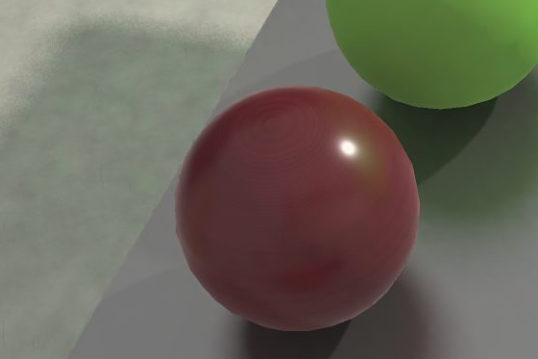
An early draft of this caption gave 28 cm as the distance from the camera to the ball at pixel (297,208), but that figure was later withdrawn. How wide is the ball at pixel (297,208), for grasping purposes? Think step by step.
Distance ~ 36.5 cm
Edge pixels: (175, 207), (419, 207)
Apparent span = 419 - 175 = 244 px
Focal length ~ 1390 px
Physical span = distance * apparent span / focal length = 36.5 * 244 / 1390 = 6.4 cm
